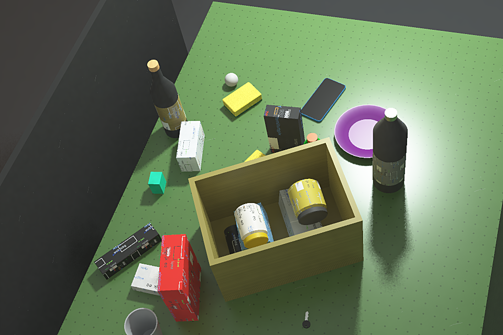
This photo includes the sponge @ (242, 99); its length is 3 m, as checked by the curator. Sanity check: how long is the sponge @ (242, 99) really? About 0.11 m, going by the photo. Is 3 m a typo?
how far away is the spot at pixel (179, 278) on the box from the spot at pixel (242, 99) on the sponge 0.7 m
